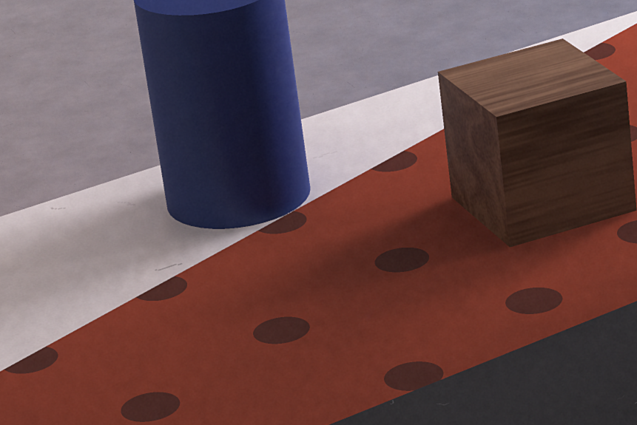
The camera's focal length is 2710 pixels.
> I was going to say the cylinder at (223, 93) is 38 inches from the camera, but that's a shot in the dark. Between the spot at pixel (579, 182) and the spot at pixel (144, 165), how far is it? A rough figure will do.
94 inches.
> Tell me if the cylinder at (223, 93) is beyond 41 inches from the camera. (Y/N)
N.
